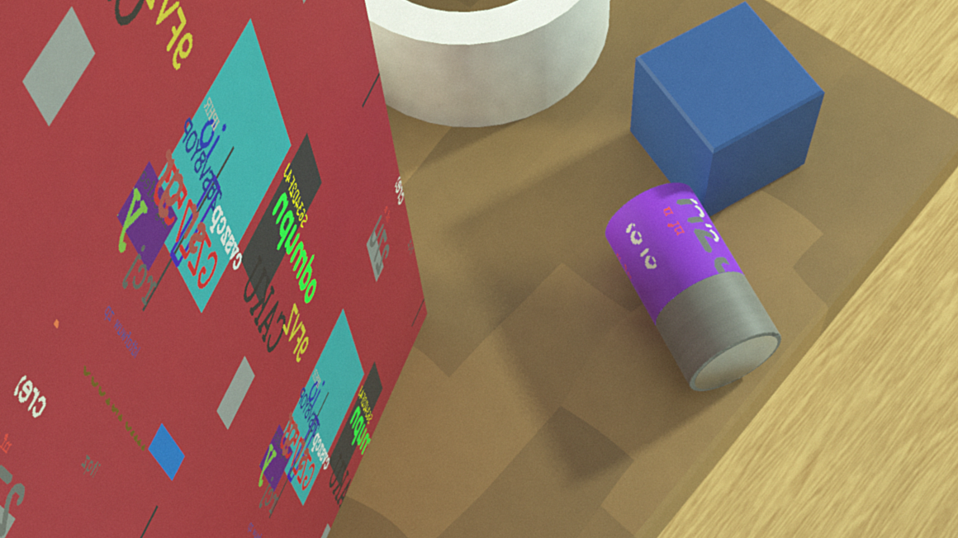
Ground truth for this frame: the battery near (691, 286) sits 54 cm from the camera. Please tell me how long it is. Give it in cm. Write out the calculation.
Depth = 54.0 cm (given)
Endpoints: (640, 193), (743, 375)
Apparent size = sqrt((743 - 640)^2 + (375 - 193)^2) = 209 px
Focal length: about 1370 px
Physical size = depth * apparent size / focal length = 54.0 * 209 / 1370 = 8.2 cm
